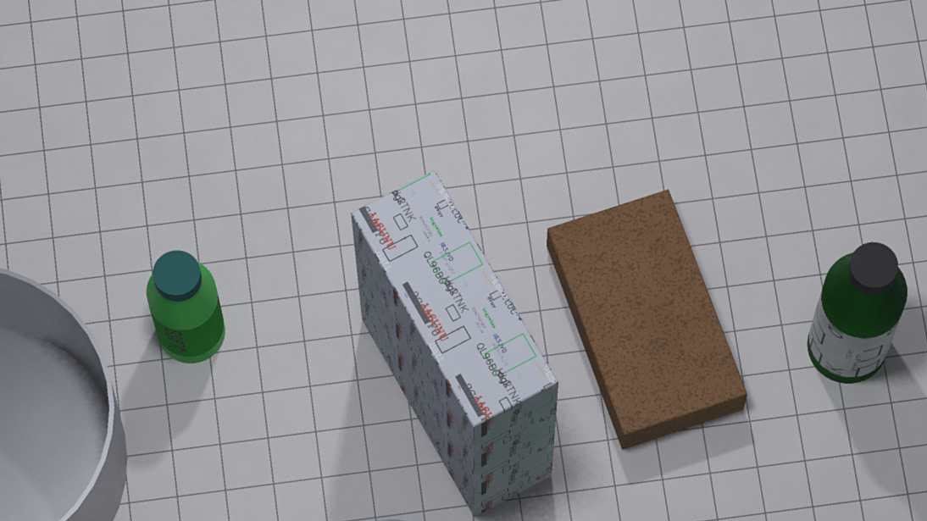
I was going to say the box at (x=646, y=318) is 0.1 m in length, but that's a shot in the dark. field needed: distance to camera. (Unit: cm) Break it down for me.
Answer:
Real span ≈ 15.5 cm
Edge pixels: (605, 209), (686, 427)
Apparent span = sqrt((686 - 605)^2 + (427 - 209)^2) = 233 px
Focal length ≈ 3410 px
Depth = focal length * real span / apparent span = 3410 * 15.5 / 233 = 226.8 cm
